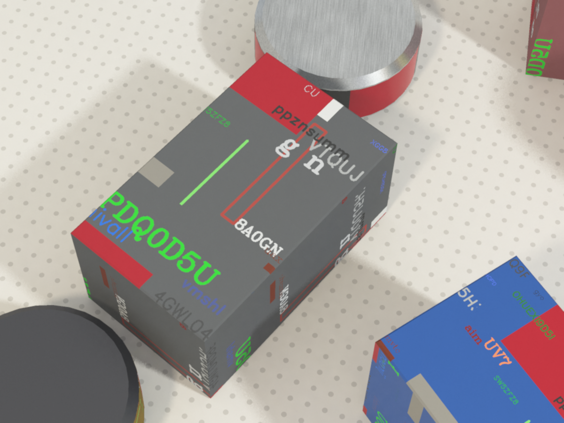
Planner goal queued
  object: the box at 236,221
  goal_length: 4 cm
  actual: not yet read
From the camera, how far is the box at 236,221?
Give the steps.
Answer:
Actual size ≈ 14.1 cm
Edge pixels: (127, 329), (340, 104)
Size in the image = sqrt((340 - 127)^2 + (329 - 104)^2) = 310 px
Focal length ≈ 1230 px
Distance = focal length * actual size / size in the image = 1230 * 14.1 / 310 = 55.9 cm
